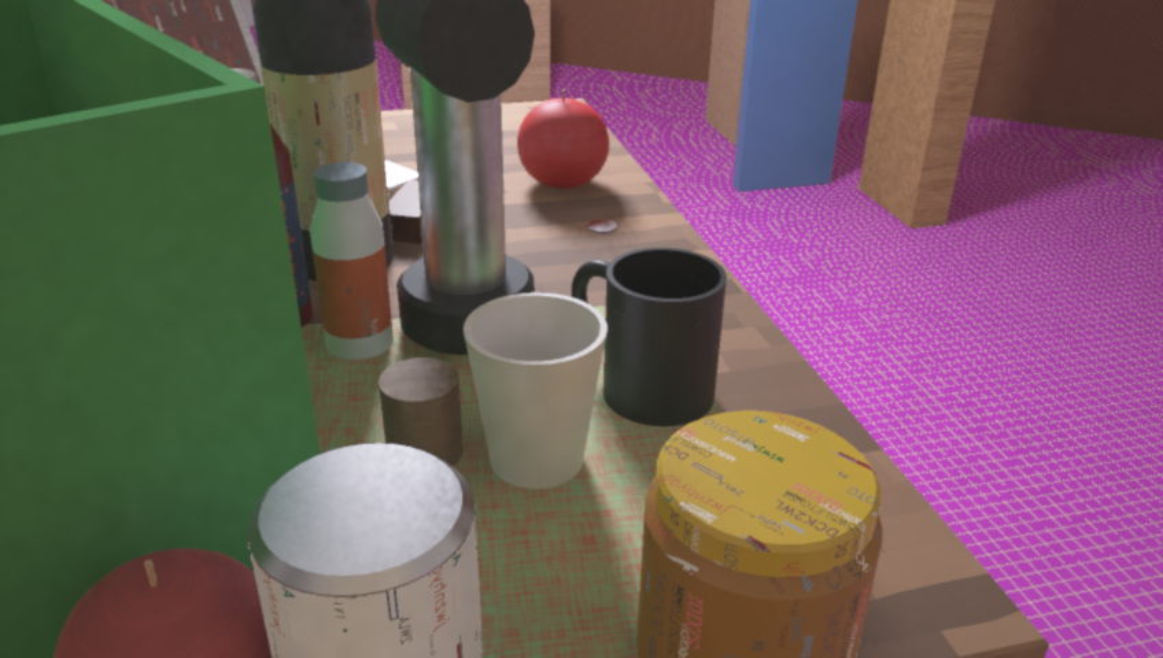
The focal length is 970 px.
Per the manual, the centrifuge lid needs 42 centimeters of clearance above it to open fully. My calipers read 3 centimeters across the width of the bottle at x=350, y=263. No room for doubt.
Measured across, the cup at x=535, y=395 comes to 4.3 centimeters.
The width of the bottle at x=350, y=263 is 3 centimeters.
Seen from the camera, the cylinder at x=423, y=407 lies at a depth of 35.1 centimeters.
